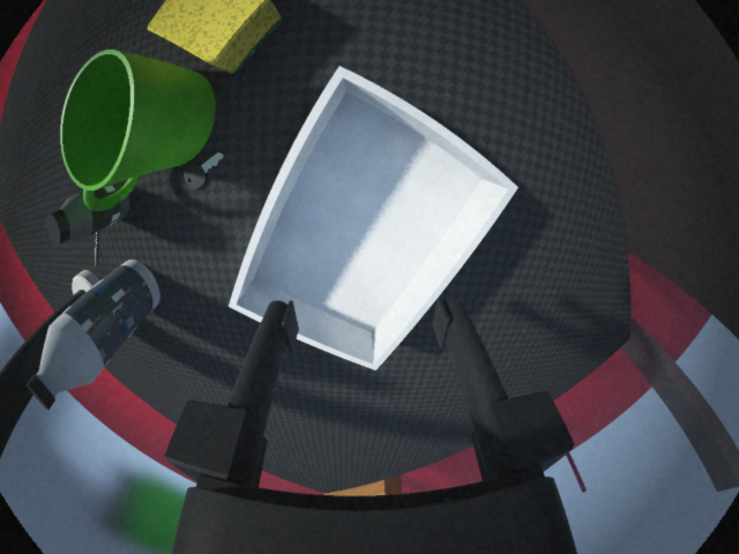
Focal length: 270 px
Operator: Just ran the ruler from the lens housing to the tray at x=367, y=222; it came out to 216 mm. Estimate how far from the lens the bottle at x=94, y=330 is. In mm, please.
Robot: 141 mm.
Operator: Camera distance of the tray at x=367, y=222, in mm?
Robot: 216 mm.
